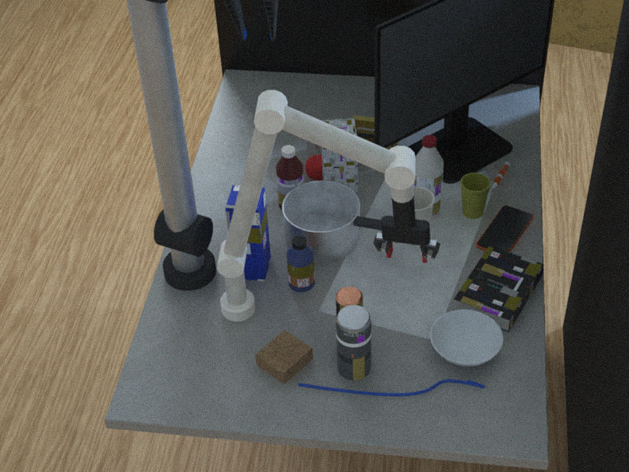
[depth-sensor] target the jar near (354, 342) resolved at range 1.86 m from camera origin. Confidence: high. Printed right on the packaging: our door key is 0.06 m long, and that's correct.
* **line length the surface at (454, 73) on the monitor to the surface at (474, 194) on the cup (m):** 0.26
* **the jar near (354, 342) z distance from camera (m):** 1.86
